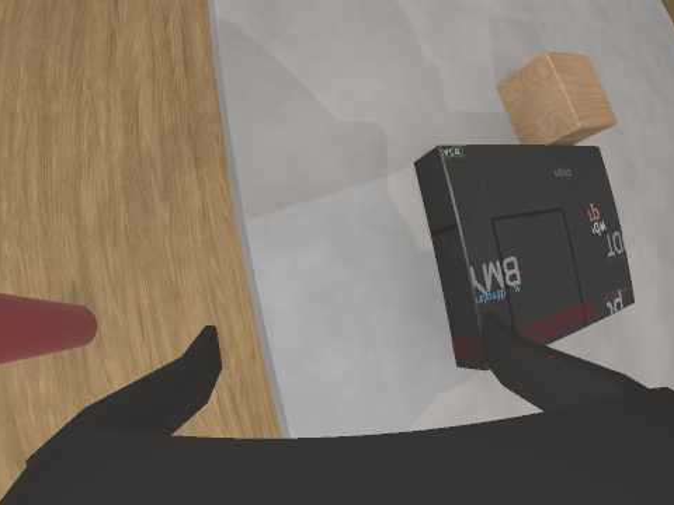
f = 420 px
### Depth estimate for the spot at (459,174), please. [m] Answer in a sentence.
The depth of the spot at (459,174) is 0.178m.

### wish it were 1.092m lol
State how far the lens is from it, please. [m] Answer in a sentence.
The distance between the lens and the spot at (459,174) is 0.178m.

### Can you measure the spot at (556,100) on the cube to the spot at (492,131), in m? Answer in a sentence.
The vector from the spot at (556,100) on the cube to the spot at (492,131) has a length of 0.043m.

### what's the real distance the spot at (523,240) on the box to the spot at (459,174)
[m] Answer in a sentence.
The vector from the spot at (523,240) on the box to the spot at (459,174) has a length of 0.045m.

